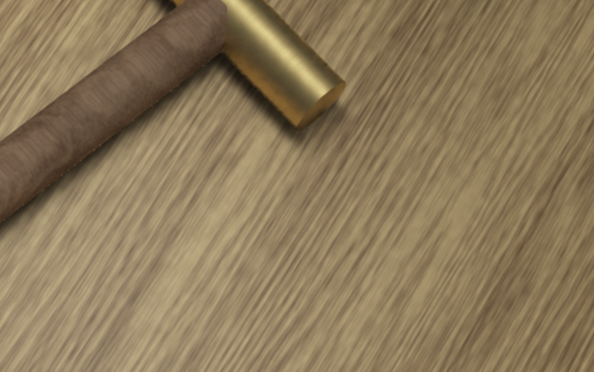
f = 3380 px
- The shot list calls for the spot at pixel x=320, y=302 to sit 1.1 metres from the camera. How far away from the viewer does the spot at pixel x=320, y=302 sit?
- Around 1.31 metres
